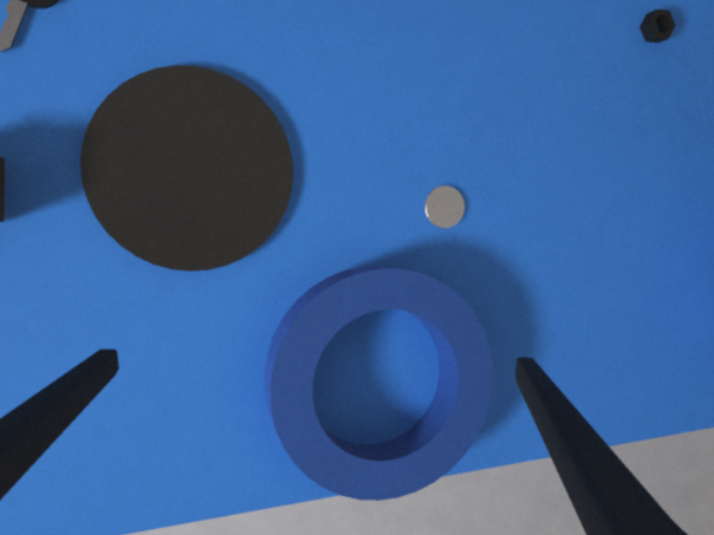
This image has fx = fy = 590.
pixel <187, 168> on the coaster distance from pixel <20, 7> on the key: 9.5 centimetres
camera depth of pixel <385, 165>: 31.1 centimetres
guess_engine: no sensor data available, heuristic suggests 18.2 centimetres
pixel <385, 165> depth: 31.1 centimetres
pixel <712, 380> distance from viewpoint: 37.9 centimetres
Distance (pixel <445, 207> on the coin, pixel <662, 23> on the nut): 17.6 centimetres
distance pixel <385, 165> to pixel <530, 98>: 9.4 centimetres
